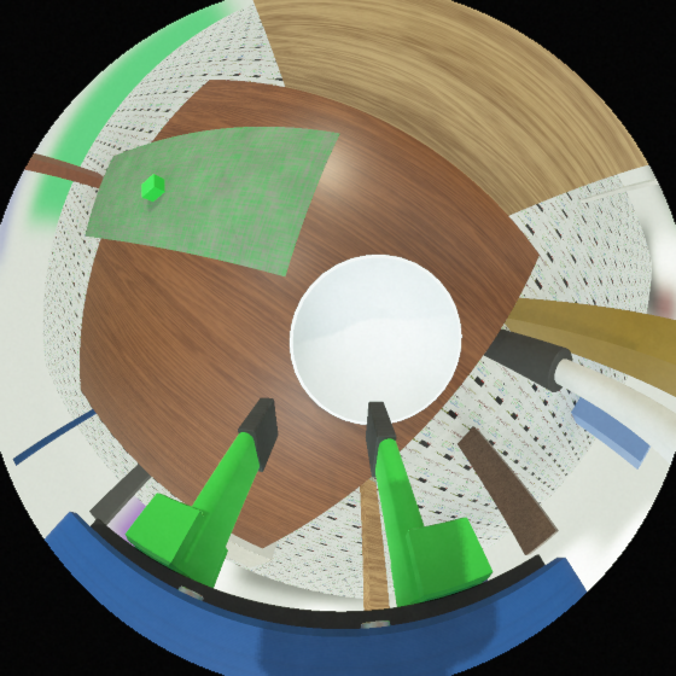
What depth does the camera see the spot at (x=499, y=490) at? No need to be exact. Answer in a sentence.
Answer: The range from the camera to the spot at (x=499, y=490) is 79 cm.
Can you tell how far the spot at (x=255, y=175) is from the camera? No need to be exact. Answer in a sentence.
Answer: In camera coordinates, the spot at (x=255, y=175) has a depth of 25 cm.
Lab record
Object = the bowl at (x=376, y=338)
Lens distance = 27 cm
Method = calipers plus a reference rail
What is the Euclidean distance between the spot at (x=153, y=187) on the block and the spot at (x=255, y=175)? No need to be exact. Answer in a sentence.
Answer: In the real scene, the spot at (x=153, y=187) on the block and the spot at (x=255, y=175) are separated by 19 cm, point to point.
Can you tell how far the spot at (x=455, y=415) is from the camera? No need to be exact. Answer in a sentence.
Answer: The spot at (x=455, y=415) sits 124 cm from the camera.
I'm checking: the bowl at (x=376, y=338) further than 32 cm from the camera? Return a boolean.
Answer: False
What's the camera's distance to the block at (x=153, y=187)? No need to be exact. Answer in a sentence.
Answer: The depth of the block at (x=153, y=187) is 21 cm.
